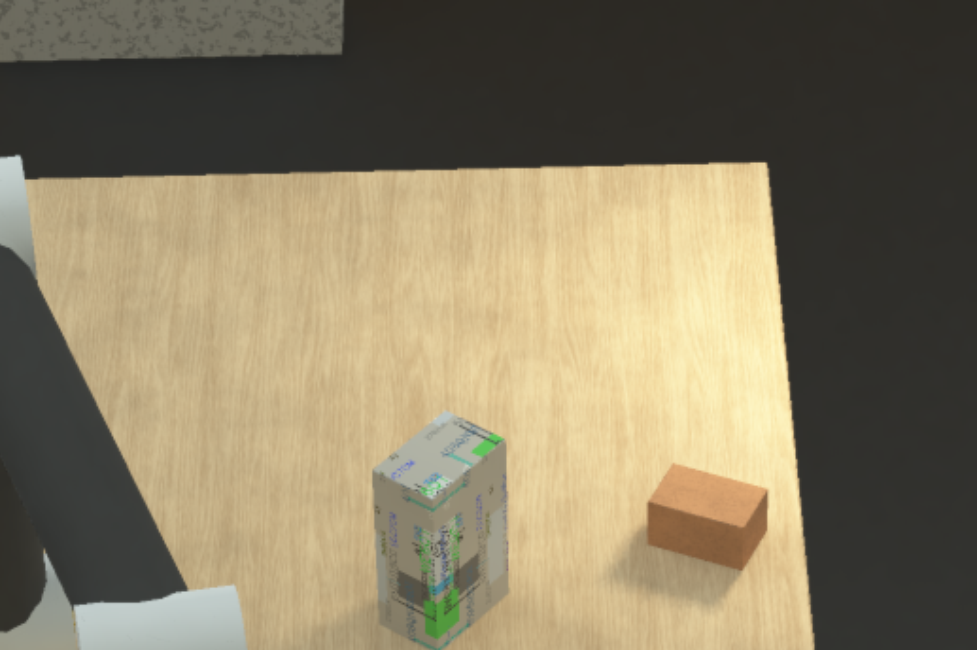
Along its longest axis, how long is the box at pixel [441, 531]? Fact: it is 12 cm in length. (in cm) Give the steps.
Actual size ≈ 12.0 cm (as stated)
There's nothing to calculate: the length is 12.0 cm.
